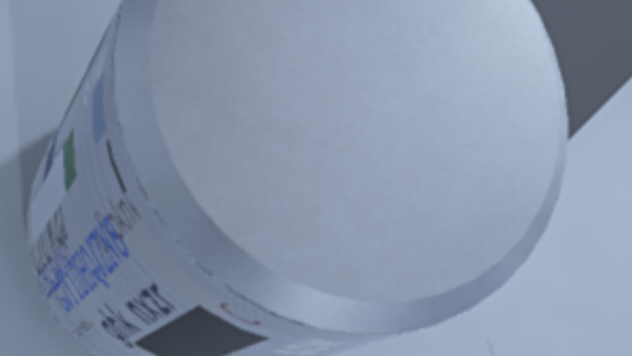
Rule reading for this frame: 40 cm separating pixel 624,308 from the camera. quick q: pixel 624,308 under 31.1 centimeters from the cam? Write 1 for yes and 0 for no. 0
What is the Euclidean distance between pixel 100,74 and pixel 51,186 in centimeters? 6.9 centimeters
